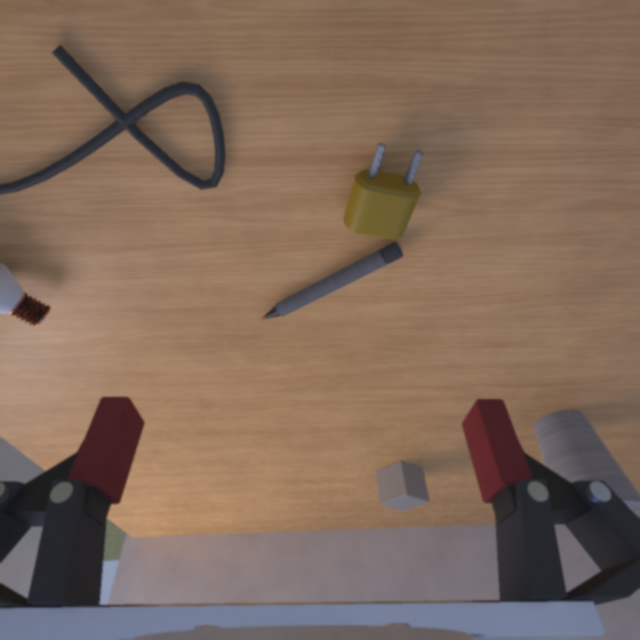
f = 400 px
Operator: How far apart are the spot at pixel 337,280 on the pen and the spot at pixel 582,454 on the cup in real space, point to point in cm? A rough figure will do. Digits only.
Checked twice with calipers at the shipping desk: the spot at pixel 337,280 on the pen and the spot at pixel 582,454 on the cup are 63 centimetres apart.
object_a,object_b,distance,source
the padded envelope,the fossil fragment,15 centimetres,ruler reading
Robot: 63
